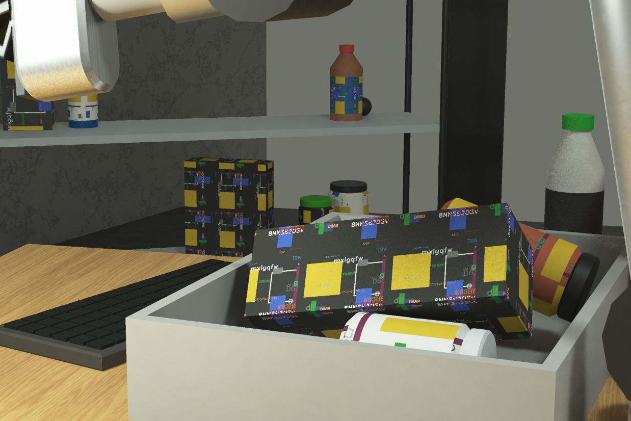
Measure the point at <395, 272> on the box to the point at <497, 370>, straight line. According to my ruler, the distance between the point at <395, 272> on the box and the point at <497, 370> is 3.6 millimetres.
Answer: It looks closer to 169 millimetres, so I'd double-check that 3.6 millimetres.
